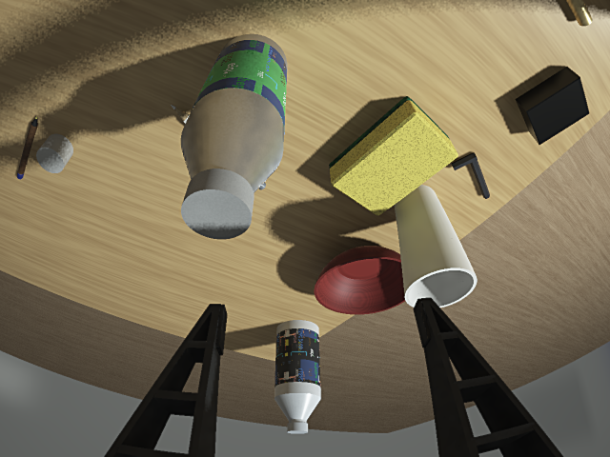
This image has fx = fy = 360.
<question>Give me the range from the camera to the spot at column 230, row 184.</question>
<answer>That's 139 mm.</answer>
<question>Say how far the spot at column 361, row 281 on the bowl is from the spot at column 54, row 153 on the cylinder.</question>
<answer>They're about 387 mm apart.</answer>
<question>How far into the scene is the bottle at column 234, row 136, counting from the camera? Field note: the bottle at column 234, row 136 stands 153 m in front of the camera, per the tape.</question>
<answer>It looks closer to 153 mm, so I'd double-check that 153 m.</answer>
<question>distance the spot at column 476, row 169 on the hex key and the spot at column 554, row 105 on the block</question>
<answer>Straight line: 102 mm.</answer>
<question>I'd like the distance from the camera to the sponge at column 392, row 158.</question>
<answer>Close to 286 mm.</answer>
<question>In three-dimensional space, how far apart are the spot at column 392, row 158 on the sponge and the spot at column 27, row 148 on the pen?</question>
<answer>~355 mm</answer>
